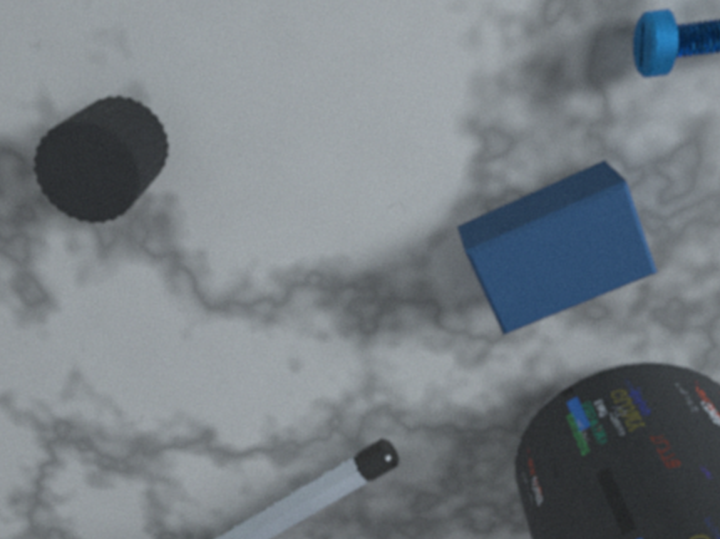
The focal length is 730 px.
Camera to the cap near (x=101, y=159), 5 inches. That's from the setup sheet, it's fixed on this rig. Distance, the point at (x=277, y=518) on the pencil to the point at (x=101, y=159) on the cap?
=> I get 3.9 inches.
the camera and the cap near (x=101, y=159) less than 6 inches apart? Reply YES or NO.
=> YES
